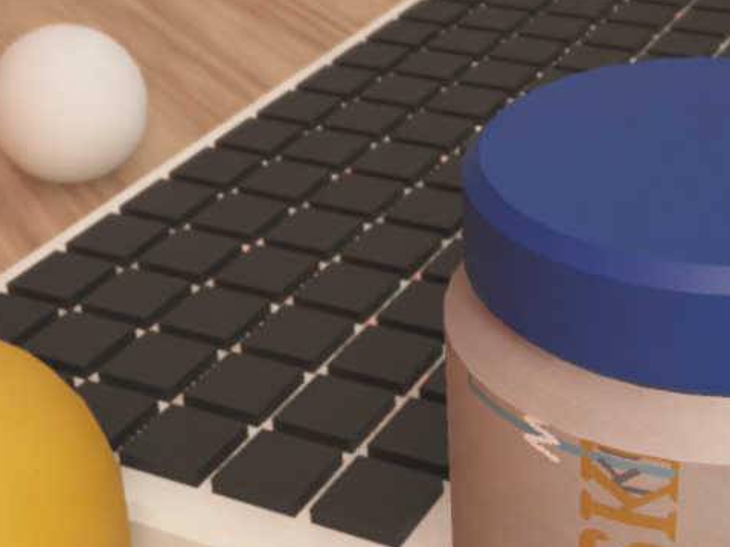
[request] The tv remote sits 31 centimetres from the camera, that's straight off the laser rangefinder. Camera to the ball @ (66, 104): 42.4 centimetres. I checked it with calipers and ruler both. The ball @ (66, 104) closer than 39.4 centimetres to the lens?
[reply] No
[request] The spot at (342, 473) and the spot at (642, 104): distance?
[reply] Approximately 11.1 centimetres
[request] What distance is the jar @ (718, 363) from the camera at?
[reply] Approximately 16.9 centimetres
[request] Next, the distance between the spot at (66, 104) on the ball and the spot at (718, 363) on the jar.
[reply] Approximately 28.8 centimetres
